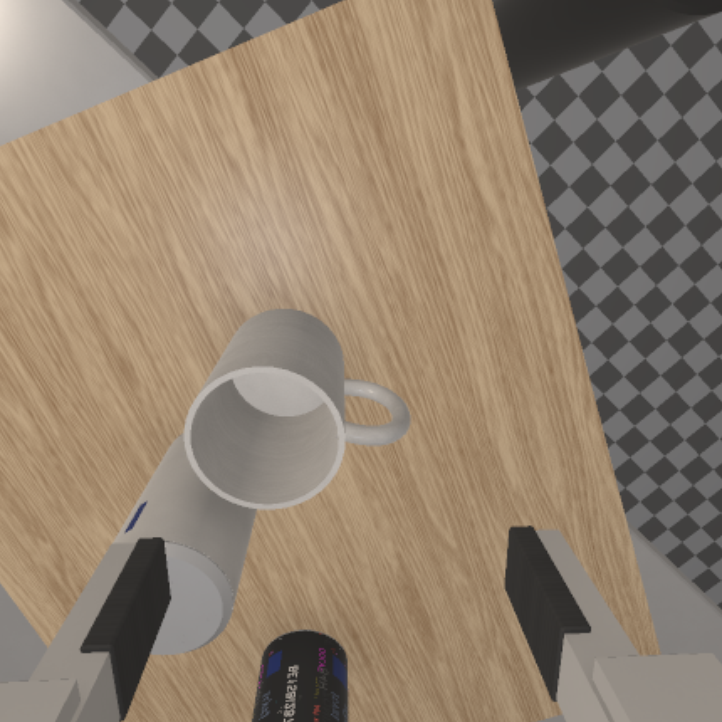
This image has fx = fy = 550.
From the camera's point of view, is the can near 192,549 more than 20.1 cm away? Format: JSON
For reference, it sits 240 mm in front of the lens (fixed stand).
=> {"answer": true}
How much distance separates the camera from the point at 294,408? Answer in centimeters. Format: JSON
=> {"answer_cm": 33.8}
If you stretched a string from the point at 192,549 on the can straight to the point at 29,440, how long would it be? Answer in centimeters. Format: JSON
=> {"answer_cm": 17.3}
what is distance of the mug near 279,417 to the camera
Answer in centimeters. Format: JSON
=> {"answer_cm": 33.9}
